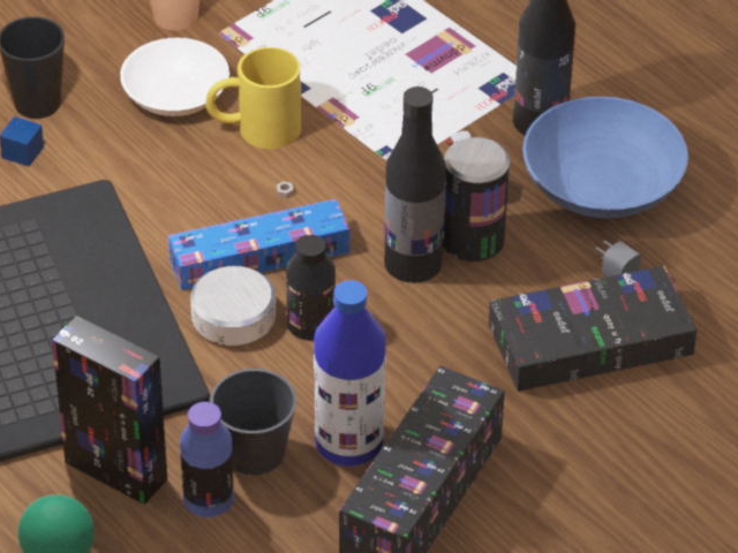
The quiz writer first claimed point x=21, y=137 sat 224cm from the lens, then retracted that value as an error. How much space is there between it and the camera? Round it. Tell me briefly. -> Somewhere near 294cm.
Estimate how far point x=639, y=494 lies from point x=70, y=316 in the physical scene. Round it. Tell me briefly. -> Approximately 60cm.
